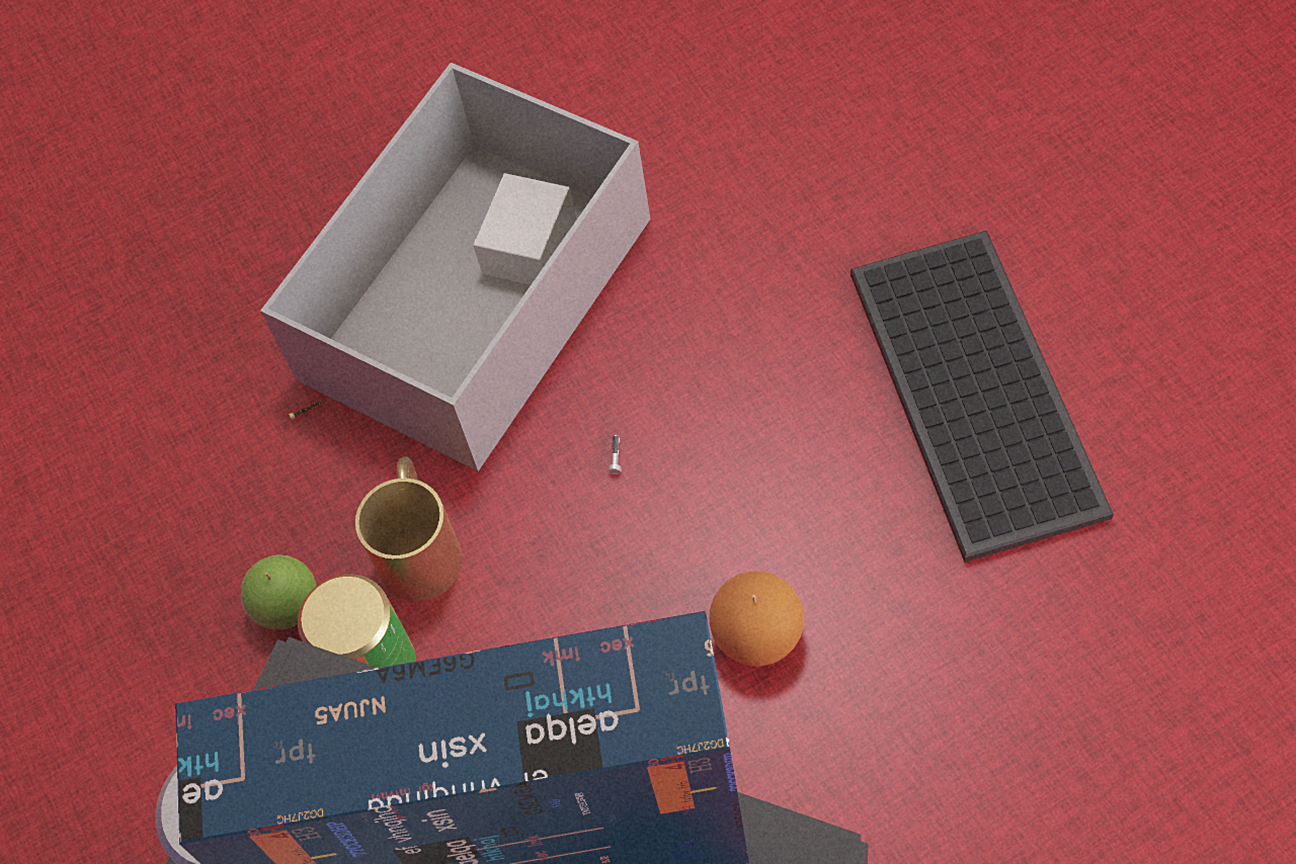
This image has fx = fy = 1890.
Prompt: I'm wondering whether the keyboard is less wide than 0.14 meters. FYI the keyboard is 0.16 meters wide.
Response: no

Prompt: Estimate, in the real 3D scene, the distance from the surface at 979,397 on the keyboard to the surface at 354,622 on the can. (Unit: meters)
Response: 0.7

